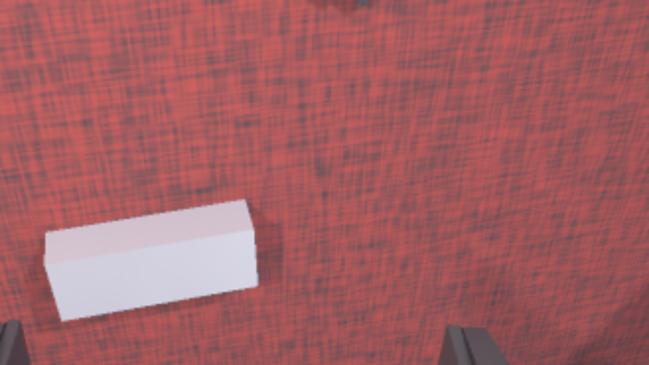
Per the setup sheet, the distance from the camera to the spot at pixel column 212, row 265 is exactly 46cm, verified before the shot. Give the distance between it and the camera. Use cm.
46cm
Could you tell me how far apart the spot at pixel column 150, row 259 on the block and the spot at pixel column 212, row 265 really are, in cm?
3.8cm
